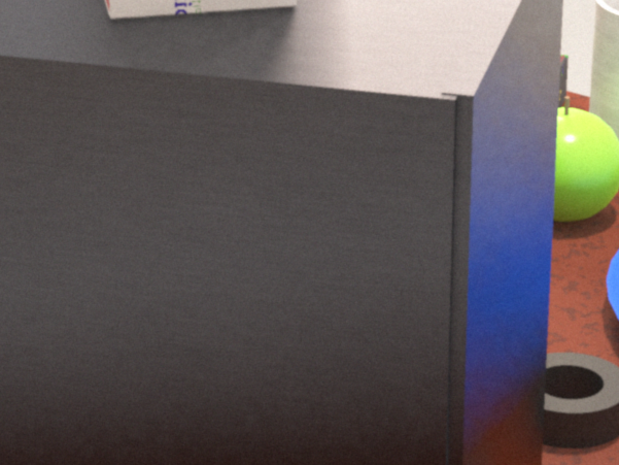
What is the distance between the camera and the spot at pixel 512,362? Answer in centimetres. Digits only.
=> 94.3
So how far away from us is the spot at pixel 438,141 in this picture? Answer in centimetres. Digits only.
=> 79.5
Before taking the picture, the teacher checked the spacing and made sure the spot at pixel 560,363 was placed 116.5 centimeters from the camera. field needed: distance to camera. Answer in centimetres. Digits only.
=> 116.5
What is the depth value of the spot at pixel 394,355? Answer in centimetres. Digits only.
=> 84.5
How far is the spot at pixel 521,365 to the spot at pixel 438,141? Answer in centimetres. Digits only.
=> 20
